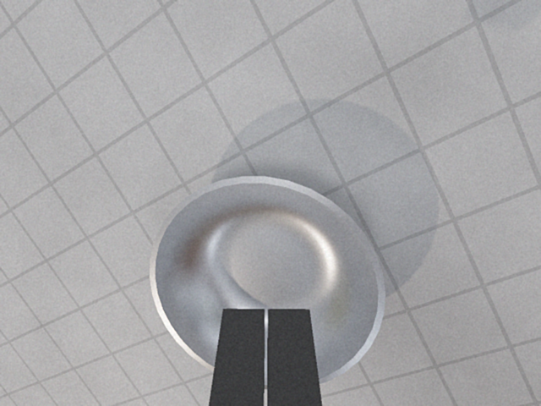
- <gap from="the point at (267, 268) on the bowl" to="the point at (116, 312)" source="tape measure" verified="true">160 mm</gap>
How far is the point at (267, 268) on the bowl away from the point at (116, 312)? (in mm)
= 160
